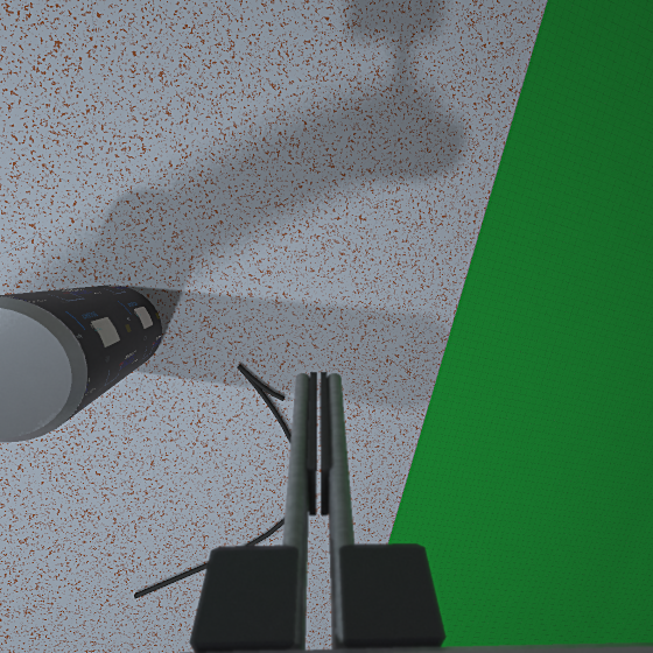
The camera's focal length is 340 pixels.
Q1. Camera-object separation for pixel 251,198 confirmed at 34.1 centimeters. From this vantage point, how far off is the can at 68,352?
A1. roughly 19.2 centimeters

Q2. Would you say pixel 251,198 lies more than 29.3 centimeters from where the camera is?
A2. yes

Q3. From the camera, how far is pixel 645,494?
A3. roughly 160.8 centimeters

